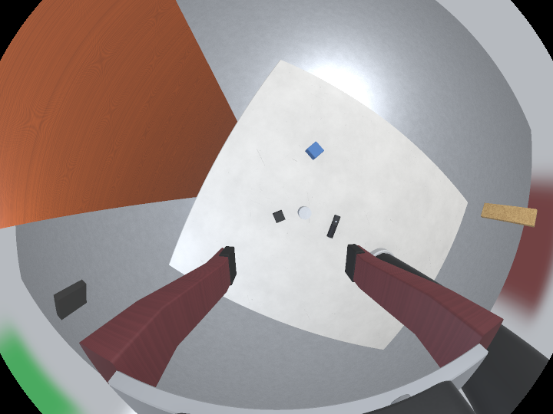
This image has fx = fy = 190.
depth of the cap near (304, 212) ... 0.39 meters
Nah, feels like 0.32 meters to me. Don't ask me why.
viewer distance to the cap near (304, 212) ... 0.39 meters
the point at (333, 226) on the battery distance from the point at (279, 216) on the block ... 0.12 meters
